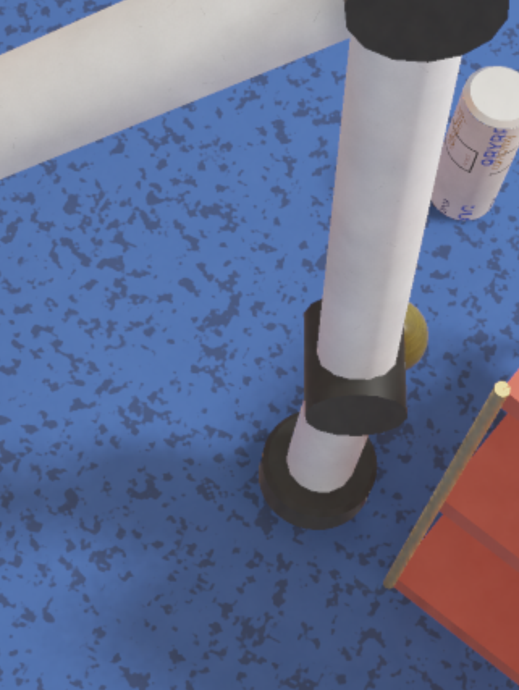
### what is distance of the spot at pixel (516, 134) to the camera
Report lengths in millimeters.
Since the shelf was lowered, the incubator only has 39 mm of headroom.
1118 mm.

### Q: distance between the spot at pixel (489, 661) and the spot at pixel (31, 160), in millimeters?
556 mm.

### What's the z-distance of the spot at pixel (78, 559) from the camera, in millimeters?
1070 mm.

